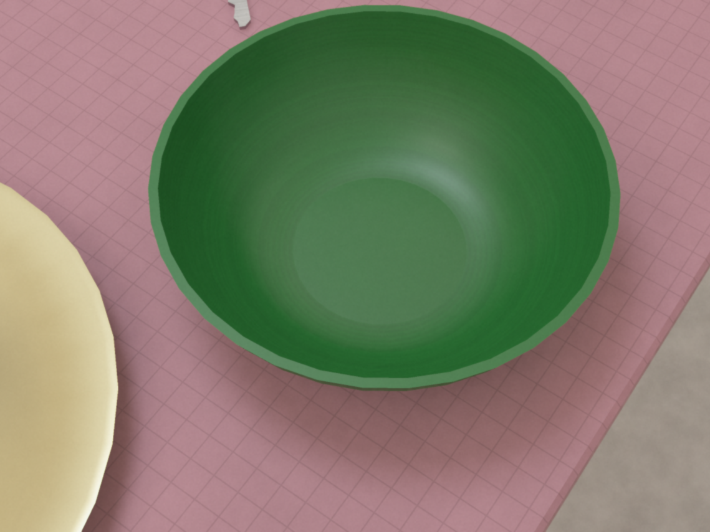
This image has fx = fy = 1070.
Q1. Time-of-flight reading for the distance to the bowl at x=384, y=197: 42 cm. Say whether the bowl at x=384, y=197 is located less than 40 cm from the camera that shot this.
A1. no

